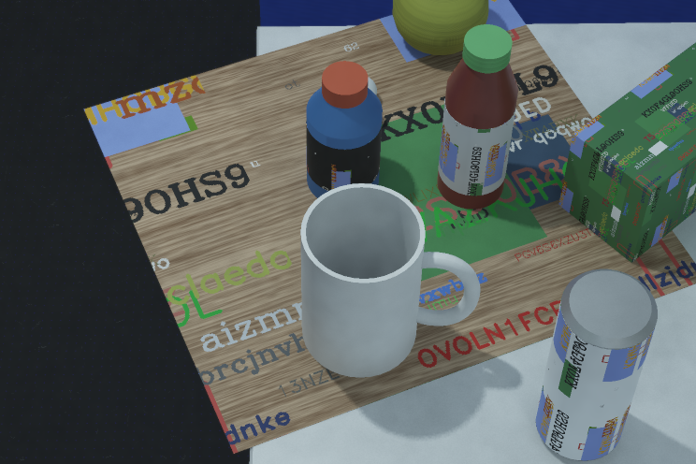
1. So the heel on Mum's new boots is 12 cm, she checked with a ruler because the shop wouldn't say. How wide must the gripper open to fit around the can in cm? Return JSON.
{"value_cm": 5.1}
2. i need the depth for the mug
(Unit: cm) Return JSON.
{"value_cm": 91.1}
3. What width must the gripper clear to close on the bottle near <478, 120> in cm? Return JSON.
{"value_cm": 4.5}
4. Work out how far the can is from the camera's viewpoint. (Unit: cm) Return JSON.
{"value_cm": 84.4}
